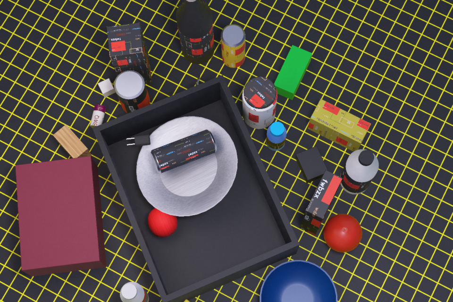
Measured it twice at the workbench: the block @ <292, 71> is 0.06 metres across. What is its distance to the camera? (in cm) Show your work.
Actual size ~ 6.0 cm (given)
Endpoints: (281, 67), (302, 77)
Size in pixels = sqrt((302 - 281)**2 + (77 - 67)**2) = 23 px
Focal length ~ 880 px
Depth = focal length * actual size / size in pixels = 880 * 6.0 / 23 = 229.6 cm
